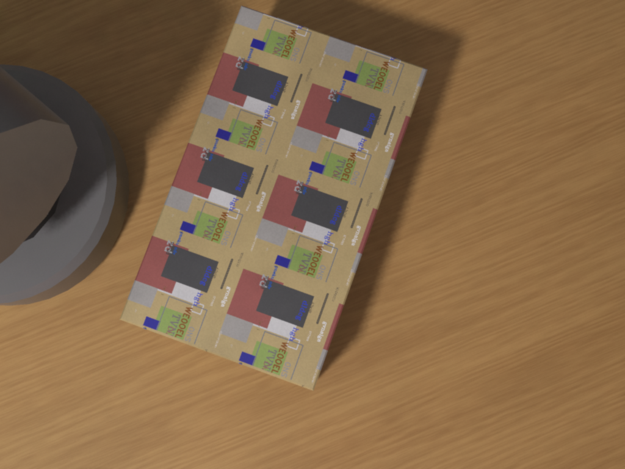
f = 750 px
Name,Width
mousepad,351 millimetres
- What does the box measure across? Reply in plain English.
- Close to 101 millimetres.
